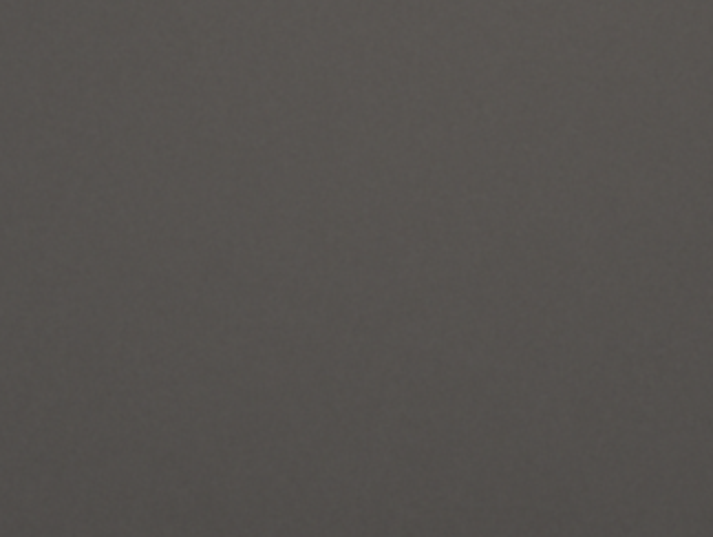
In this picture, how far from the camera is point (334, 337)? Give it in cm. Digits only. 15
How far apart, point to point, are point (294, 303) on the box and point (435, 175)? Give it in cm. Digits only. 4
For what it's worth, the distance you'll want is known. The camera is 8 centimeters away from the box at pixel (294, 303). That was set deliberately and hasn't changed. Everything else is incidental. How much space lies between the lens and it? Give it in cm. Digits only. 8
